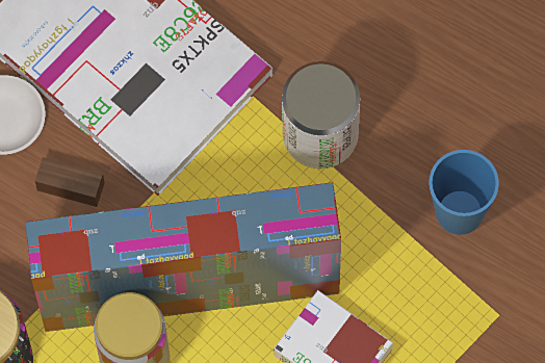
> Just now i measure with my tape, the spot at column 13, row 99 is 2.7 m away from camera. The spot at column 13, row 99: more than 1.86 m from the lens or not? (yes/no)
yes
